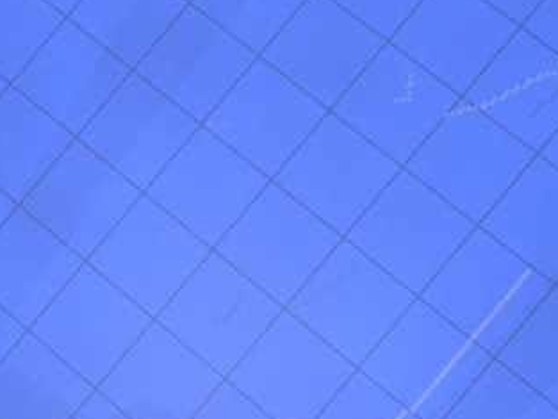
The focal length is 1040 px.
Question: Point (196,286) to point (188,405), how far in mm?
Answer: 17 mm

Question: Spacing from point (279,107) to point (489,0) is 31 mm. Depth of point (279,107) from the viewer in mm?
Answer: 143 mm

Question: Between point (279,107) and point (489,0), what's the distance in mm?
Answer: 31 mm

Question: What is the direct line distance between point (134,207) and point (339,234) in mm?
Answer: 27 mm

